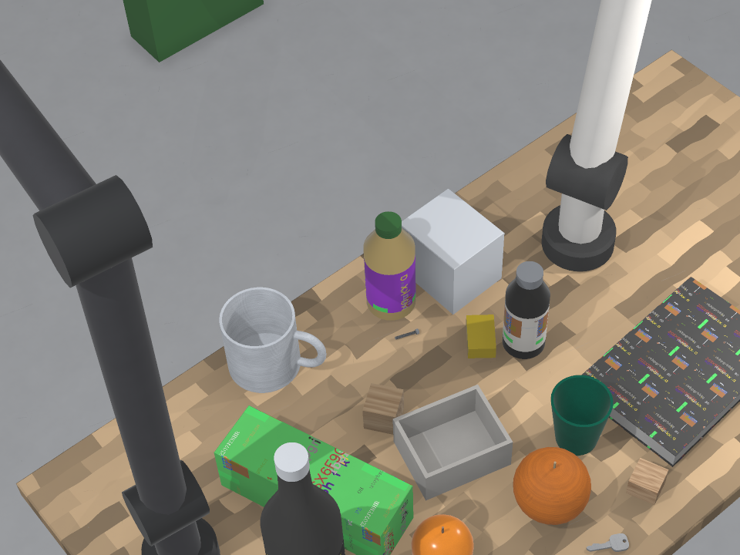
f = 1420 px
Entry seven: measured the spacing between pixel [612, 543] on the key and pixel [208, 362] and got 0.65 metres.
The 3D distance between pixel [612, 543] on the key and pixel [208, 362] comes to 0.65 metres.
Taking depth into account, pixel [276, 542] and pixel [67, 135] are 2.35 metres apart.
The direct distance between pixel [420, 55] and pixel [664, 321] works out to 1.98 metres.
